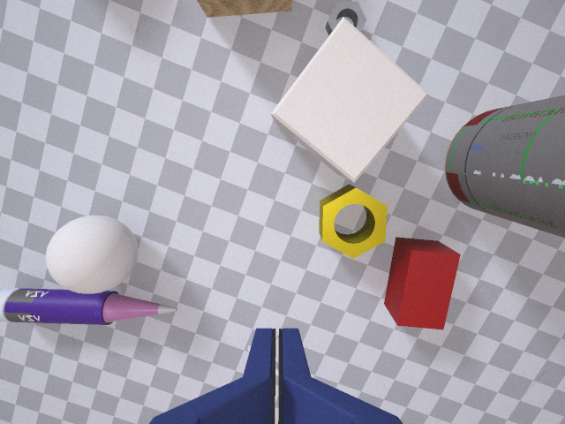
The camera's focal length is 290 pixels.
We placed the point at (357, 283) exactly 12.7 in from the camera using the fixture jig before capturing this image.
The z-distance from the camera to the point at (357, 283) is 12.7 in.
